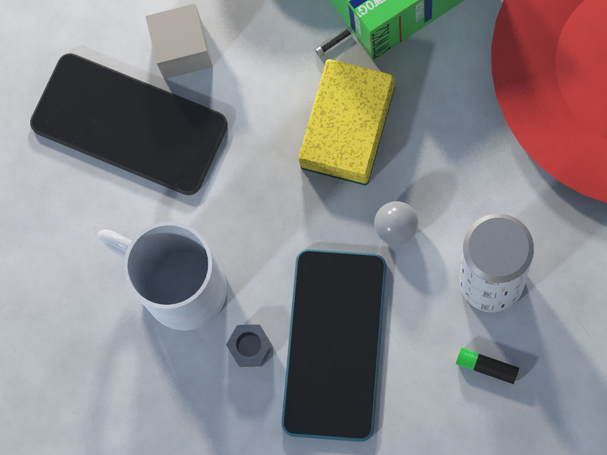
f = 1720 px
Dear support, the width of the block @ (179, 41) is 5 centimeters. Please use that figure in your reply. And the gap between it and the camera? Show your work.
Physical size ~ 5.0 cm (from the question)
Edge pixels: (152, 48), (204, 35)
Size in the image = sqrt((204 - 152)**2 + (48 - 35)**2) = 54 px
Distance from the camera = focal length * physical size / size in the image = 1720 * 5.0 / 54 = 159.3 cm
